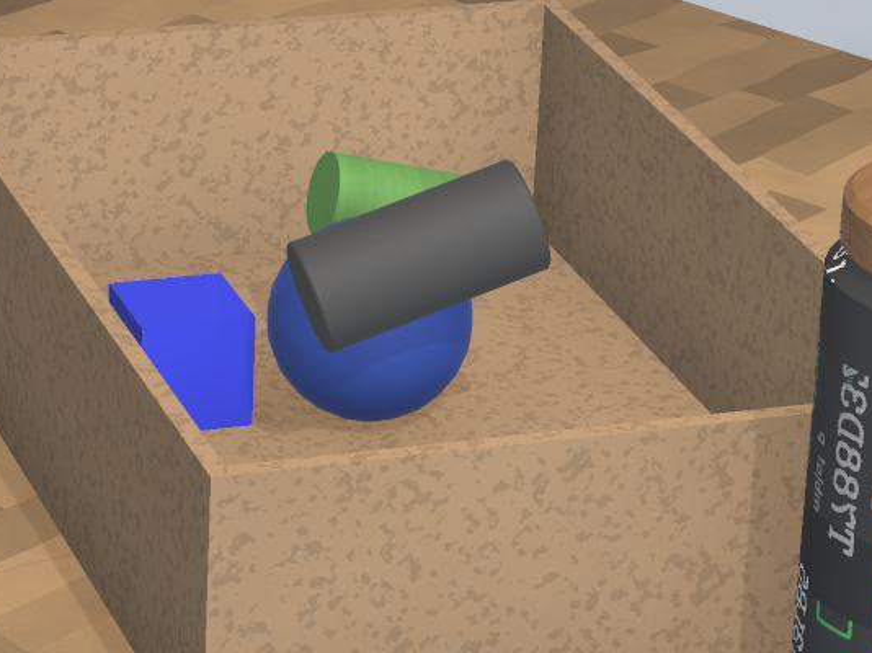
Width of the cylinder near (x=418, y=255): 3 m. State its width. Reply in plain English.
I think there's been a mix-up: it looks like 3 cm, not 3 m.
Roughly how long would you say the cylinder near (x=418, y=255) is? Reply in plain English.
Around 7 cm, longest side.
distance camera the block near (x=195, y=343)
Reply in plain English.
Somewhere near 125 cm.
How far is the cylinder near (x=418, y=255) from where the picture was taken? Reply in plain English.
Somewhere near 121 cm.
